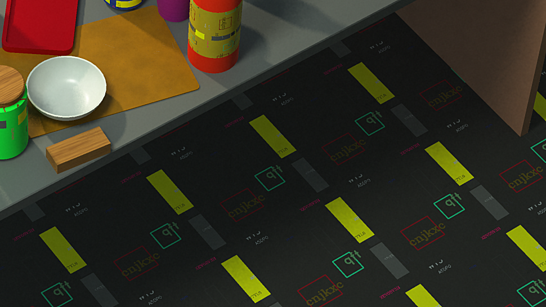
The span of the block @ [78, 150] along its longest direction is 10 centimeters.
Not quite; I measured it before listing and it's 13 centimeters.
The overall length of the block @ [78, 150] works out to 13 centimeters.
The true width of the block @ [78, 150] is 6 centimeters.
